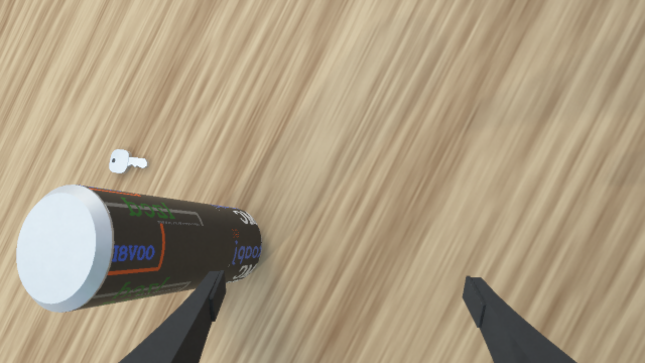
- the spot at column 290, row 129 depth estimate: 28.3 centimeters
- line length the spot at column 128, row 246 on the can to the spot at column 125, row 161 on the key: 18.8 centimeters
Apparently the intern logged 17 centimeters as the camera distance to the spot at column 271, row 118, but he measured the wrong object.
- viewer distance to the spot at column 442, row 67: 25.3 centimeters
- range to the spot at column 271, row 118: 29 centimeters
